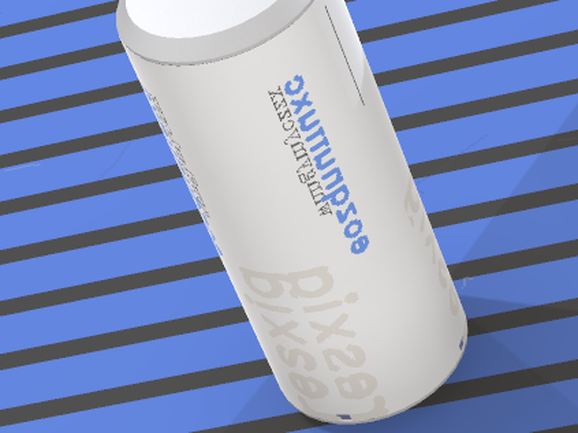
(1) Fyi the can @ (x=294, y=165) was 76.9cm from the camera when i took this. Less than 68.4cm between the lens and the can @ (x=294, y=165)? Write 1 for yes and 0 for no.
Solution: 0
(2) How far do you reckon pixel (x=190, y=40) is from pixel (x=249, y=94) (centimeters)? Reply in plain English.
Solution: Measured point to point, pixel (x=190, y=40) and pixel (x=249, y=94) are 2.3cm apart.
